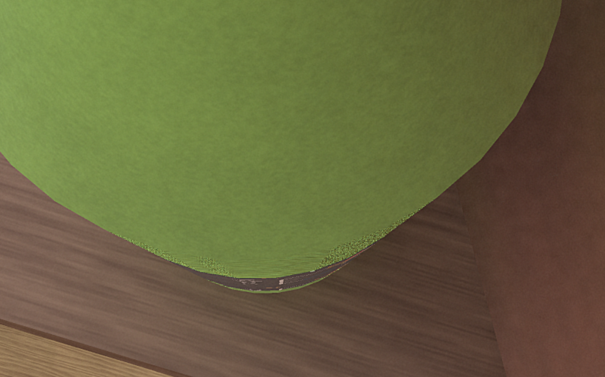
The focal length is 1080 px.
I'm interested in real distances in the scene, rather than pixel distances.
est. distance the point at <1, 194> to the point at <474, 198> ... 0.162 meters.
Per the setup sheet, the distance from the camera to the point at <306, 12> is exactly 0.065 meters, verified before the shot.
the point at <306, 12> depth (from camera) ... 0.065 meters.
